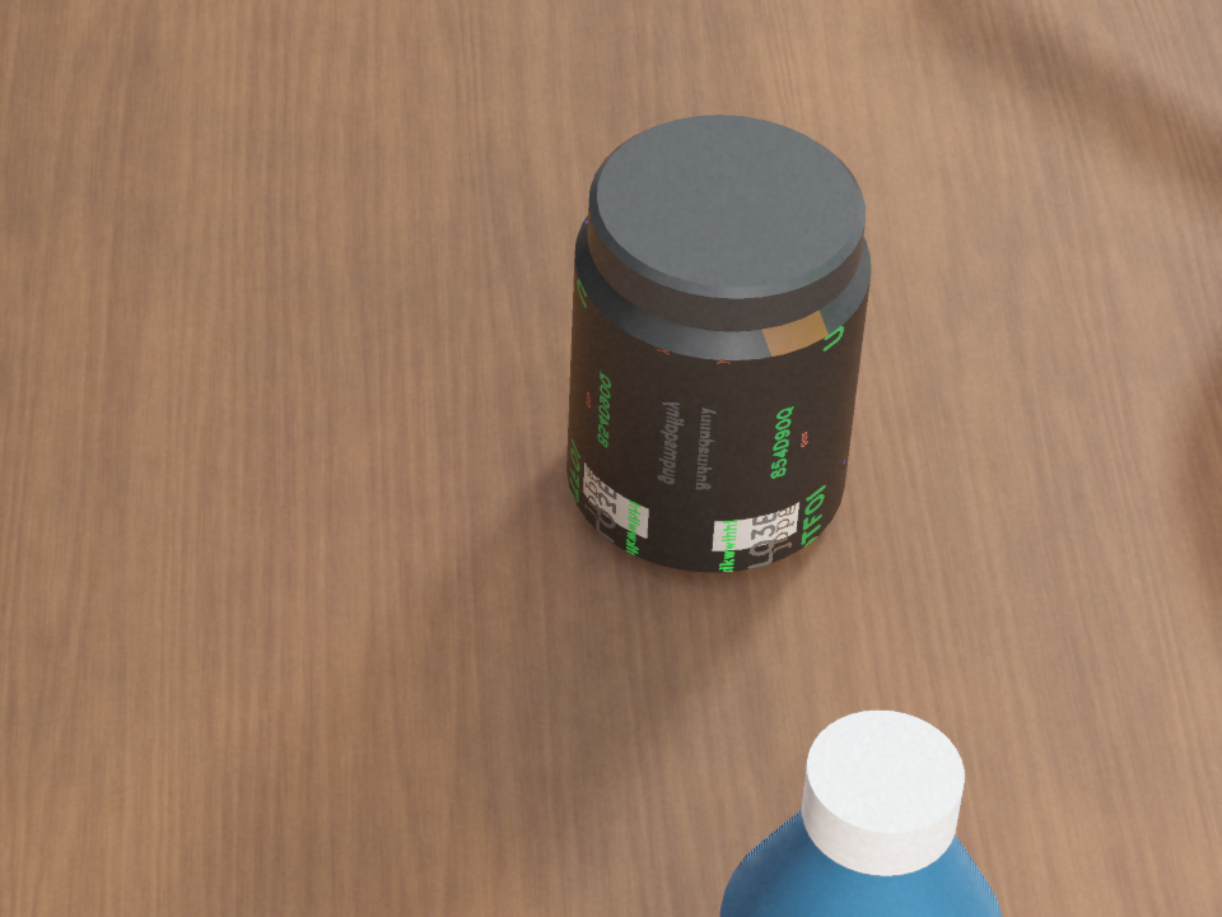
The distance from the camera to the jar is 82 cm.
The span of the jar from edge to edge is 7.4 cm.
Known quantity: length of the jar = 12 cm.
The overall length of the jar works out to 12 cm.
